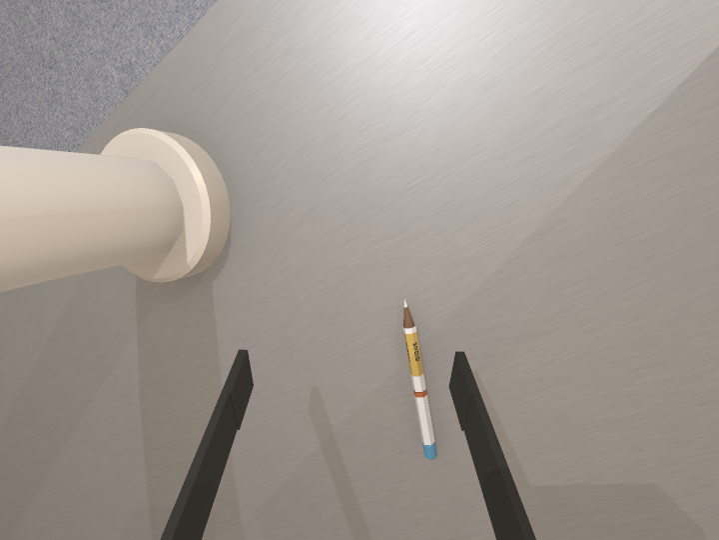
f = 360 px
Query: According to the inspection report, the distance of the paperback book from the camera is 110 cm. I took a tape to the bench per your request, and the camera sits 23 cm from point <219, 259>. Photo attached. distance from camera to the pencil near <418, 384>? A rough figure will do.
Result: approx. 20 cm
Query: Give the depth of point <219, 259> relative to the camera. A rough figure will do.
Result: 23 cm
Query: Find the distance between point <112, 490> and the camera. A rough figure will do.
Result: approx. 31 cm
